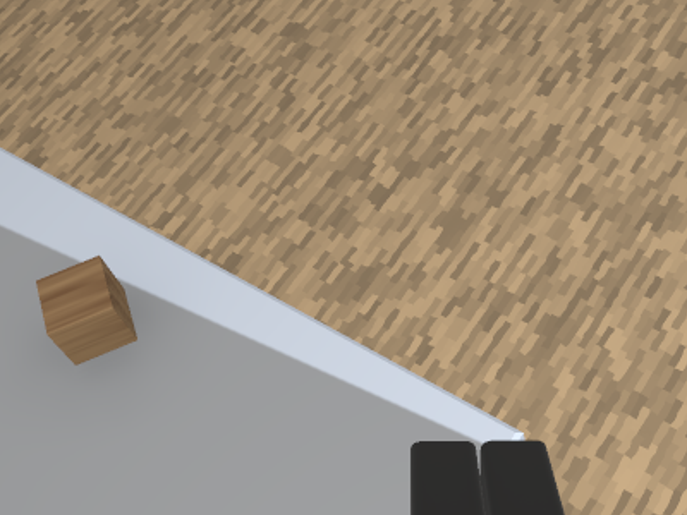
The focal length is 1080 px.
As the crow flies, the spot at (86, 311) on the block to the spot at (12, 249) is 3.1 inches.
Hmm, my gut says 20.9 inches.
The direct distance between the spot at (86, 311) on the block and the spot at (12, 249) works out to 3.1 inches.
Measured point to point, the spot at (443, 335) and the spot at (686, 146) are 15 inches apart.
